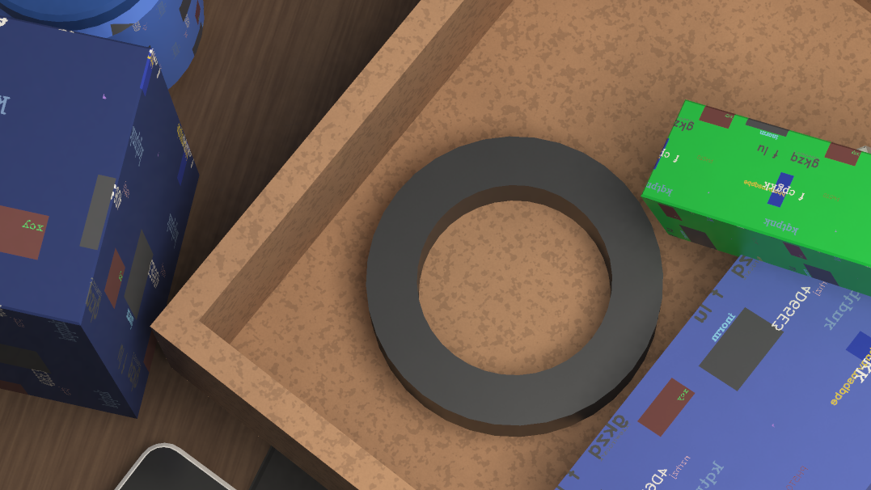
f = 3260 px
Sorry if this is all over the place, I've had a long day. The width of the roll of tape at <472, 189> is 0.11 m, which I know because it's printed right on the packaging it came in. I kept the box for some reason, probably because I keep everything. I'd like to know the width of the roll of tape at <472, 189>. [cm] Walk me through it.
Actual size = 11.0 cm (from the question)
There's nothing to calculate: the width is 11.0 cm.
